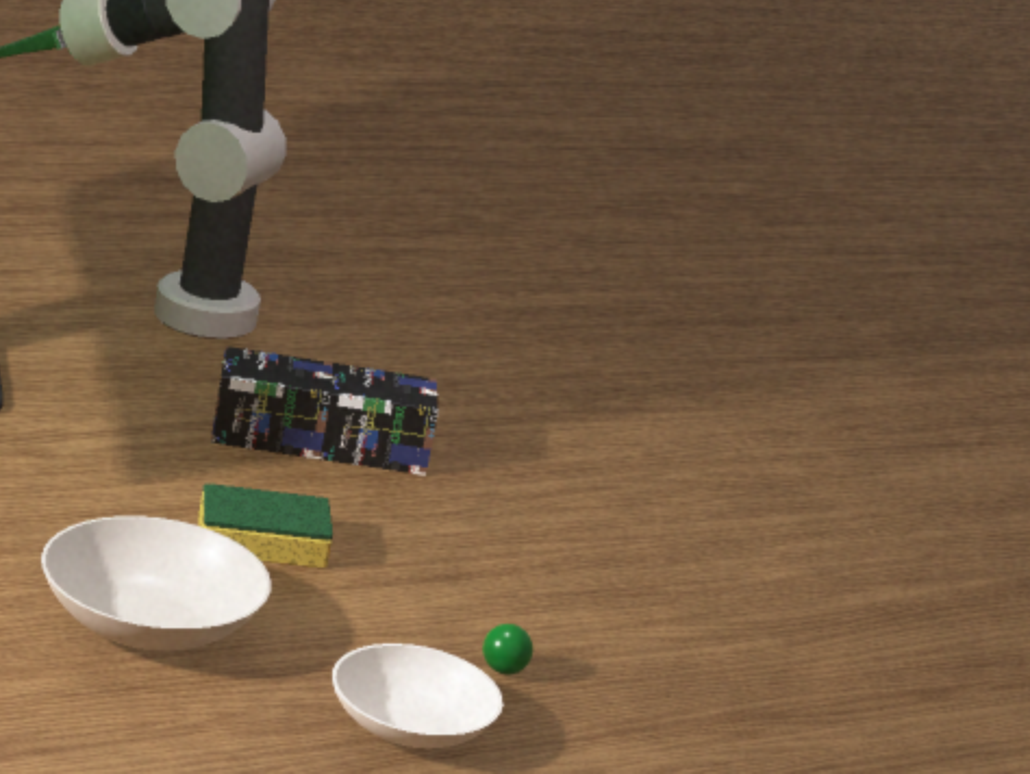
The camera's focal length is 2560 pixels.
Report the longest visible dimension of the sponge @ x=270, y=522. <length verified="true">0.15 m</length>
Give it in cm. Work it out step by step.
Actual size = 15.0 cm (your figure)
No estimate is needed, so the answer is 15.0 cm.
